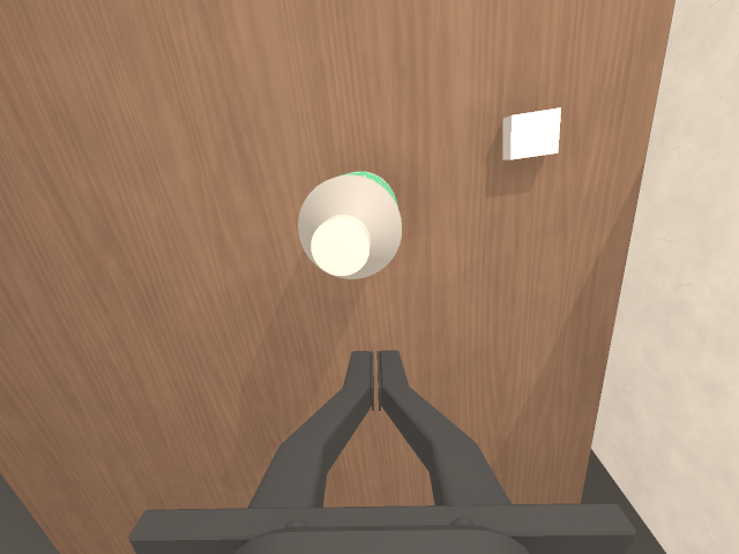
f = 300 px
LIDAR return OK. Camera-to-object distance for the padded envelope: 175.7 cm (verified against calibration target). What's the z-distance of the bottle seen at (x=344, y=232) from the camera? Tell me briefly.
15.2 cm.
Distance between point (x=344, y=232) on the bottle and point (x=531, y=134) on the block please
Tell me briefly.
About 19.1 cm, straight-line.
